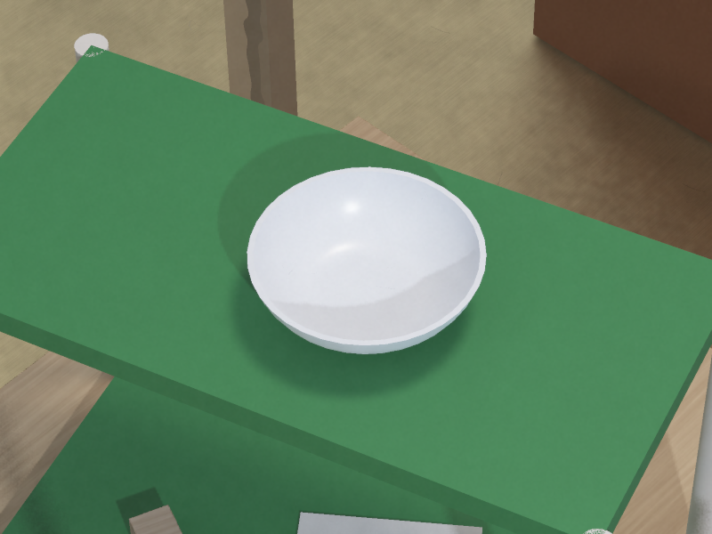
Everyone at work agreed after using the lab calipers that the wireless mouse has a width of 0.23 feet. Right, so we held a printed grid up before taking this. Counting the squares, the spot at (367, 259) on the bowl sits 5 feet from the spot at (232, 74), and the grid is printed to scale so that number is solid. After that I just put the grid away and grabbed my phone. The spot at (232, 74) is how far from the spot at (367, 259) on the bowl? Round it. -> 5 feet.
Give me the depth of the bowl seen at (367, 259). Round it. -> 5 feet.
